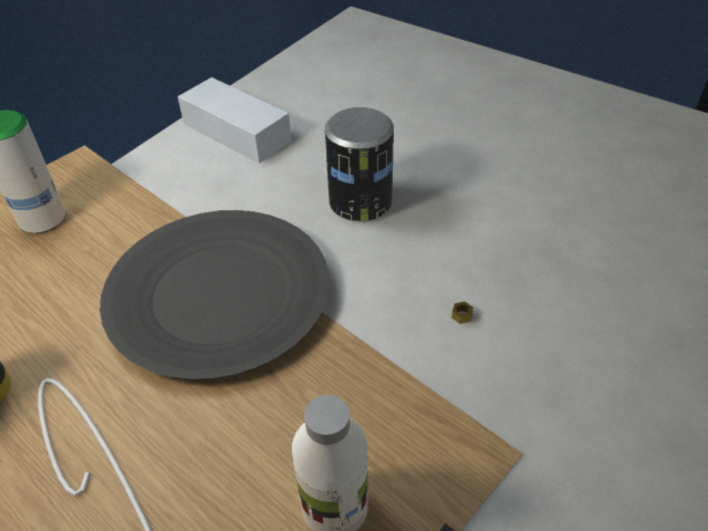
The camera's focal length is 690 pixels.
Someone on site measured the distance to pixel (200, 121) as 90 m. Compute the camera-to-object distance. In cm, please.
It looks closer to 89.7 centimeters, so I'd double-check that 90 m.
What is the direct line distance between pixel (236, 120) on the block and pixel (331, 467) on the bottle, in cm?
Roughly 52.5 centimeters.
